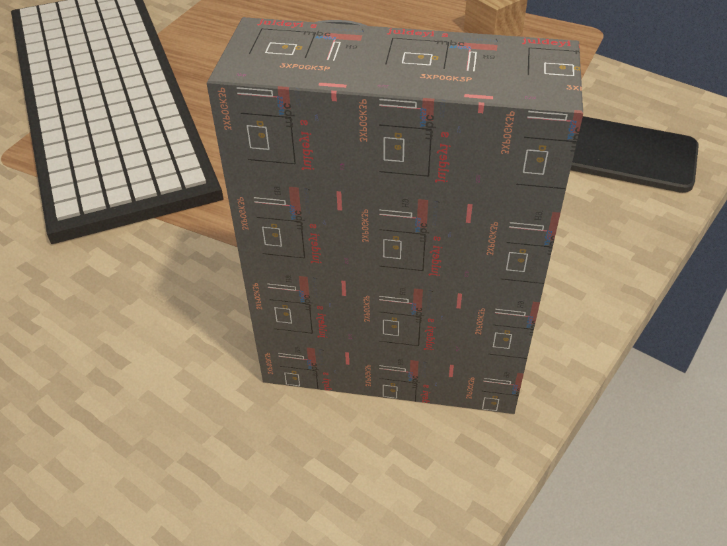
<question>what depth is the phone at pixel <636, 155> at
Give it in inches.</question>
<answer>Looks like 24.3 inches.</answer>
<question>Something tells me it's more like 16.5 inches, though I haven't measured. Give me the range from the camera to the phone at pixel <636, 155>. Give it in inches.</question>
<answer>I'd say 24.3 inches.</answer>
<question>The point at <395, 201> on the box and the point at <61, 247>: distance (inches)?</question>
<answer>~12.5 inches</answer>
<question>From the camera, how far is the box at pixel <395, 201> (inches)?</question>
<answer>Looks like 13.9 inches.</answer>
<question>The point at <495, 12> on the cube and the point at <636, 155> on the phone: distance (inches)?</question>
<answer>Estimated: 8.1 inches.</answer>
